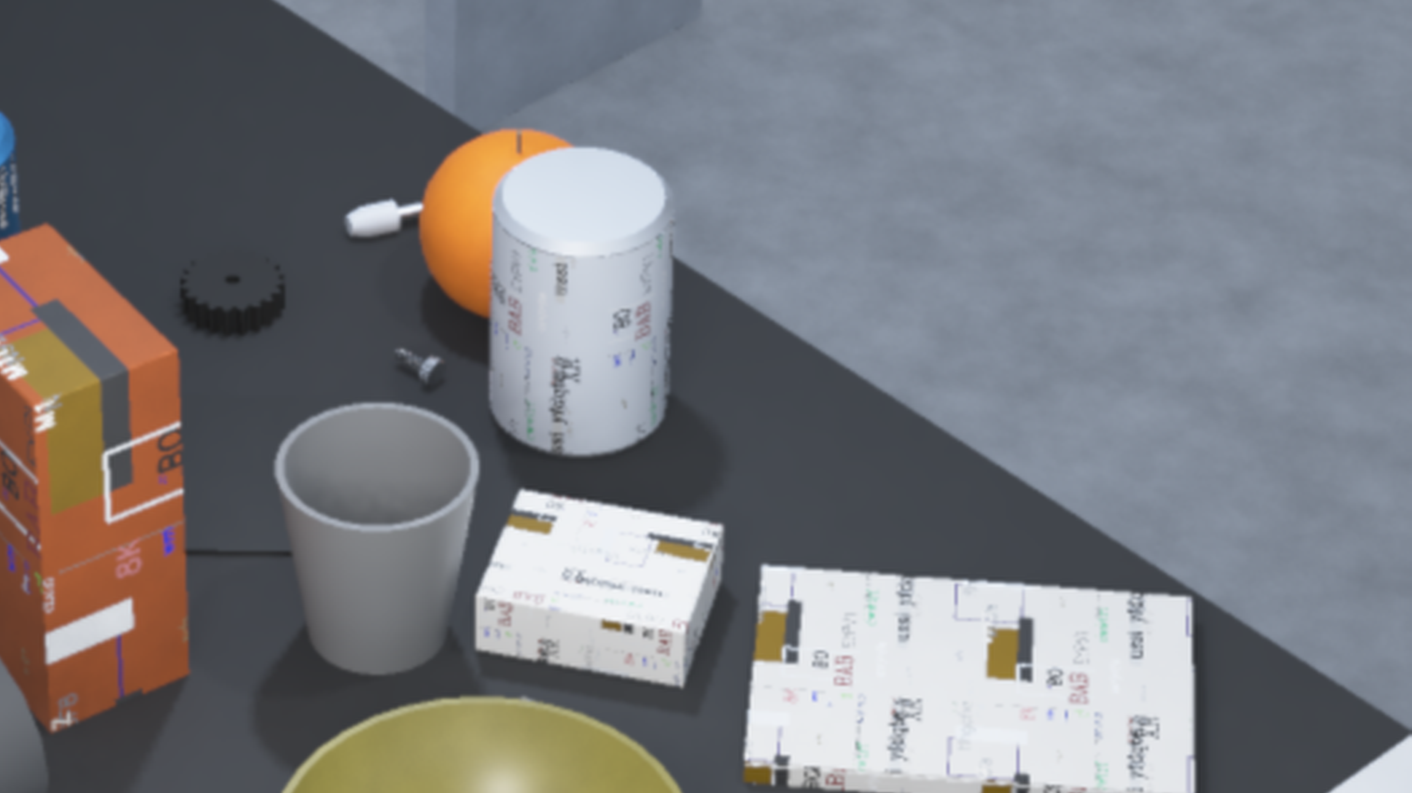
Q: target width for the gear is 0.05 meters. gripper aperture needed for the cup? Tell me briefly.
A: Just about 0.07 meters.
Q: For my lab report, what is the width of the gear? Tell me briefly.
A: Probably around 0.04 meters.
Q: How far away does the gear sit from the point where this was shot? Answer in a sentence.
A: That's 2.12 meters.
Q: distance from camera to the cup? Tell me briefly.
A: About 1.88 meters.
